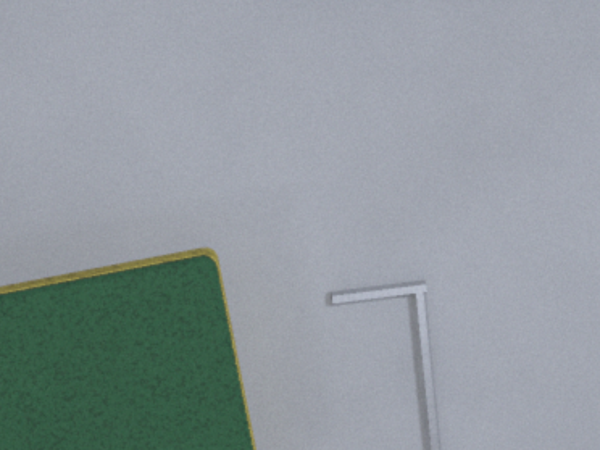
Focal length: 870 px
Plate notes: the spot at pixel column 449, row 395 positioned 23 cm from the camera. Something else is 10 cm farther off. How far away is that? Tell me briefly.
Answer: That comes to 33 cm.
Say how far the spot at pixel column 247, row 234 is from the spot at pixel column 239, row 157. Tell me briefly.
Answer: It comes to 2 cm.
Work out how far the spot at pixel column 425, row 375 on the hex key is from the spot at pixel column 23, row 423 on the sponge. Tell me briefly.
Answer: 10 cm
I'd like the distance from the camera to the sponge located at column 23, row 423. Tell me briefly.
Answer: It's 19.6 cm away.
